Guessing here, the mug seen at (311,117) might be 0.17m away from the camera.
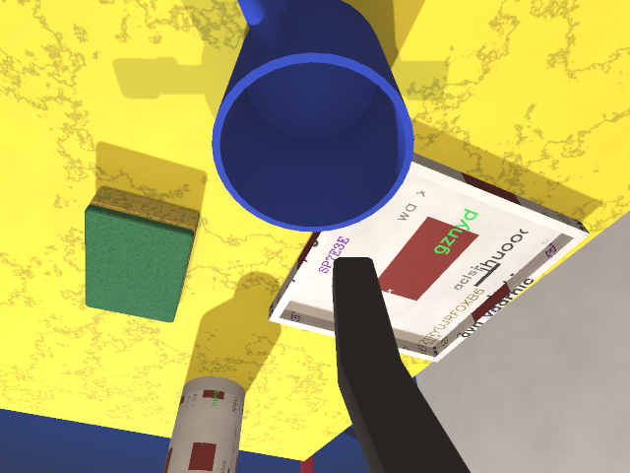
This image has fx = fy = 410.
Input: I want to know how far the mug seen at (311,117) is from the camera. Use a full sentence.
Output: The distance between the lens and the mug seen at (311,117) is 0.23m.
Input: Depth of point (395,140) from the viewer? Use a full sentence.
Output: The depth at point (395,140) is 0.173m.
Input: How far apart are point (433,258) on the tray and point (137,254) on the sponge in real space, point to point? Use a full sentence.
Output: The straight-line distance between point (433,258) on the tray and point (137,254) on the sponge is 0.212m.
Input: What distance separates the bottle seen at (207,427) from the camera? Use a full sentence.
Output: The distance between the lens and the bottle seen at (207,427) is 0.388m.
